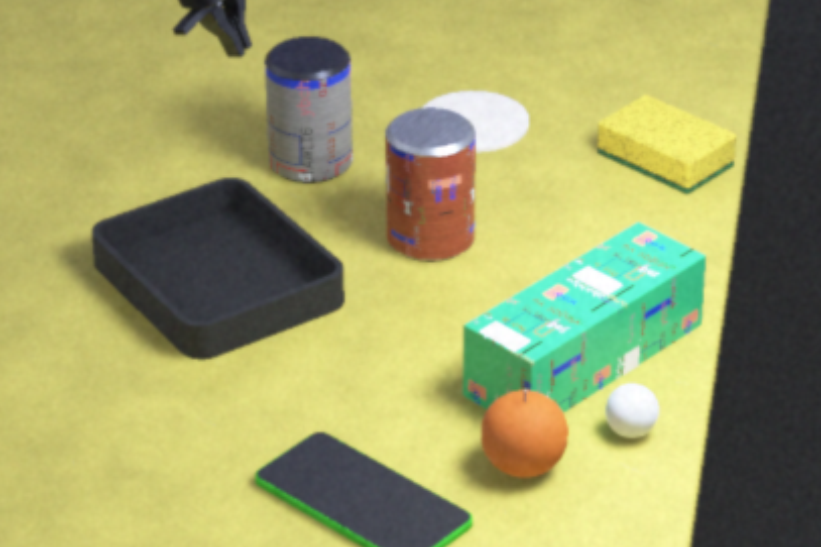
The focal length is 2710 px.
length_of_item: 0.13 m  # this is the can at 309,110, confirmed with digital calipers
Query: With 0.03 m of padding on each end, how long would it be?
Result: 0.19 m.
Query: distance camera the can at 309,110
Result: 2.39 m.
